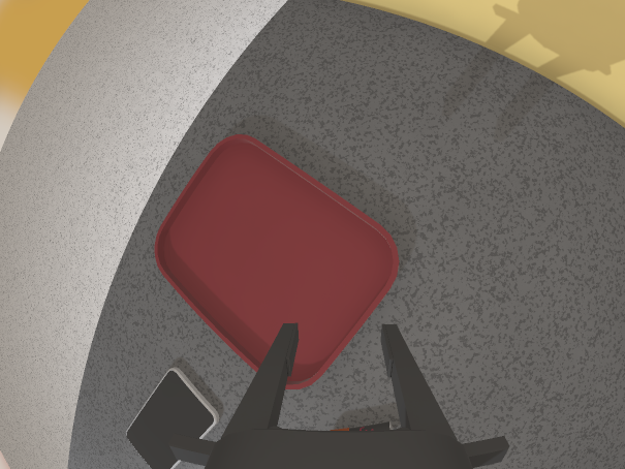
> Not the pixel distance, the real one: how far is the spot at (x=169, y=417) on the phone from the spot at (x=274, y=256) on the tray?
about 20.4 cm
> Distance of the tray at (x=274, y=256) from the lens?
about 26.2 cm
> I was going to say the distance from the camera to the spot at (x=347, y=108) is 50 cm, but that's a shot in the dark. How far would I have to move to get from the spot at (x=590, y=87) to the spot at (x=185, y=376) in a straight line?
about 48.2 cm
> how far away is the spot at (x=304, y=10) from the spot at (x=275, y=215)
about 24.4 cm
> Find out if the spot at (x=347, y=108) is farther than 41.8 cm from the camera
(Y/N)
N
